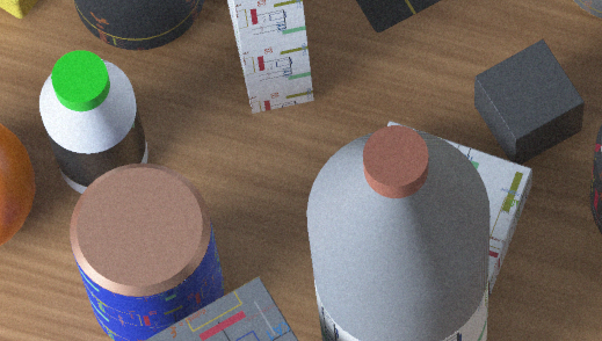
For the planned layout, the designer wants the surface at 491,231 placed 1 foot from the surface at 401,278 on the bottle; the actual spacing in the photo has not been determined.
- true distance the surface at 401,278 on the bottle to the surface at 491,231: 0.8 feet
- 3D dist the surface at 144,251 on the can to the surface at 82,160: 0.3 feet
